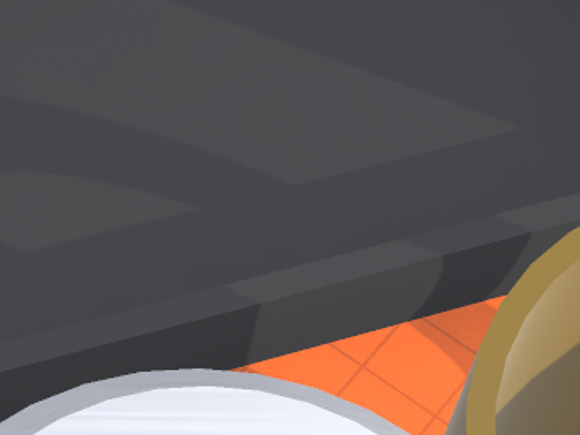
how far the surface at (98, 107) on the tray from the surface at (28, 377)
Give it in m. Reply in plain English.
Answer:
Estimated: 0.058 metres.
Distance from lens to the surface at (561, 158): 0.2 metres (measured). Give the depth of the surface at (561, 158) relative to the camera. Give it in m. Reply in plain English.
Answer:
The camera is 0.2 metres from the surface at (561, 158).
